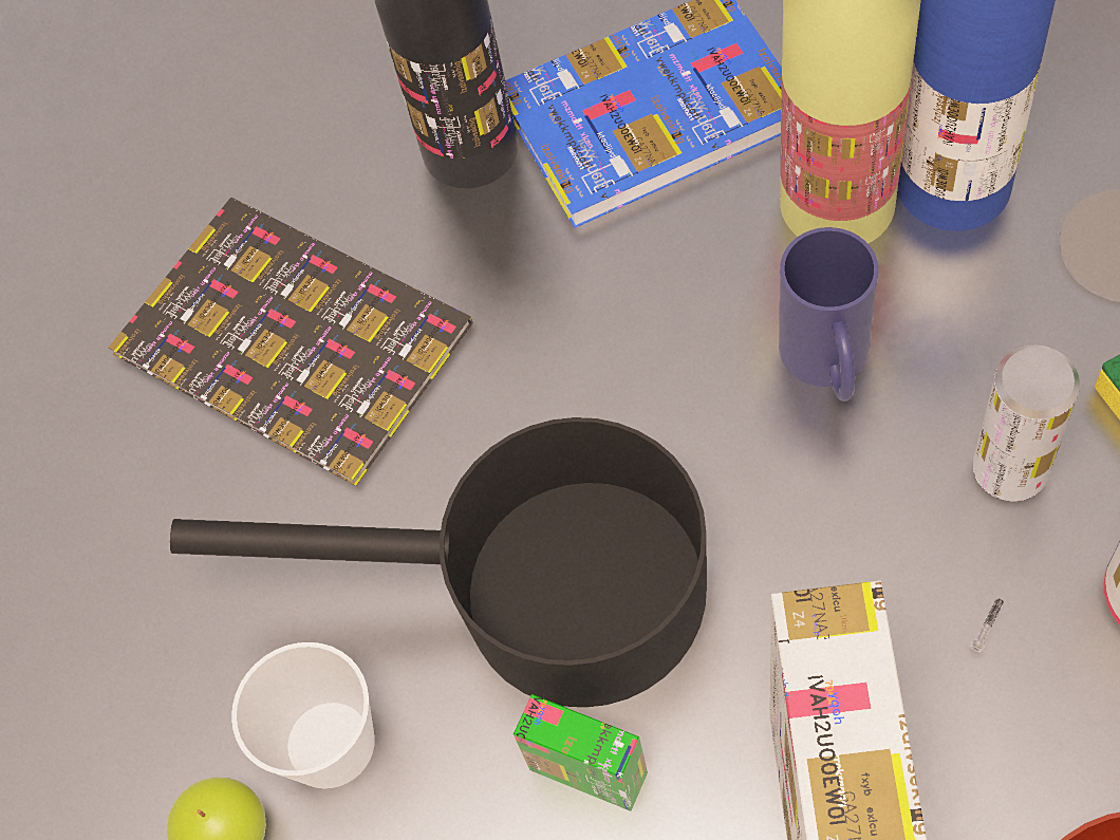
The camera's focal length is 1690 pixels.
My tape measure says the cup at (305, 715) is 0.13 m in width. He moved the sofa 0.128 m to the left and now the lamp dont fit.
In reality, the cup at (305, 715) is 0.13 m wide.
